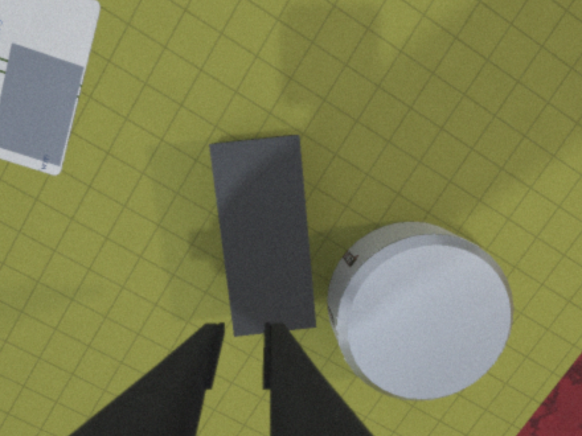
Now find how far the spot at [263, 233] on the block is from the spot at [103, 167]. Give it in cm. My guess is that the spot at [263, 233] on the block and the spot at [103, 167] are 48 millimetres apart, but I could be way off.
8.9 cm
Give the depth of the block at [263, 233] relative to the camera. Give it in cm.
18.5 cm
